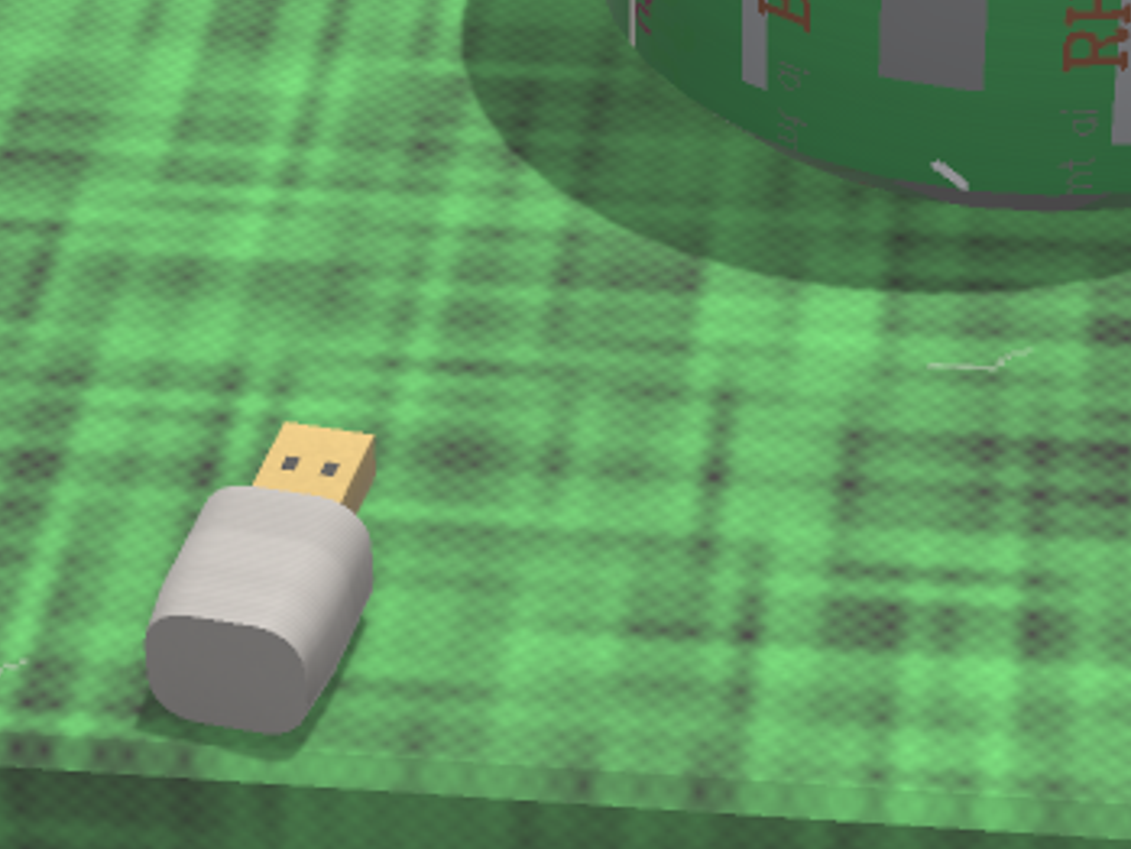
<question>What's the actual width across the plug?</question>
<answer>The width across the plug works out to 0.016 m.</answer>
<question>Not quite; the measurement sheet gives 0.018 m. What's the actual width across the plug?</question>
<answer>The span of the plug from edge to edge is 0.018 m.</answer>
